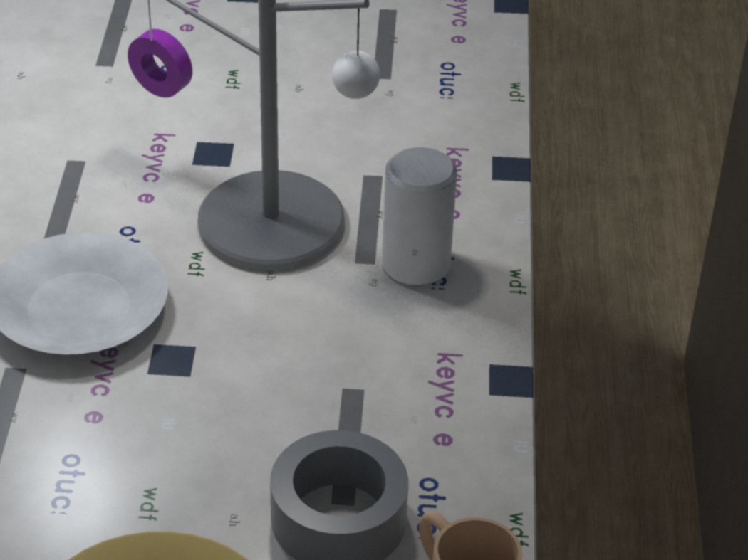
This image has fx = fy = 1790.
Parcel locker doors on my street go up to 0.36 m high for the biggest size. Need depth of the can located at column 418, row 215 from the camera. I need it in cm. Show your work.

True size ~ 6.4 cm
Edge pixels: (384, 214), (453, 218)
Size in the image = sqrt((453 - 384)**2 + (218 - 214)**2) = 69 px
Distance = focal length * true size / size in the image = 1790 * 6.4 / 69 = 166.0 cm
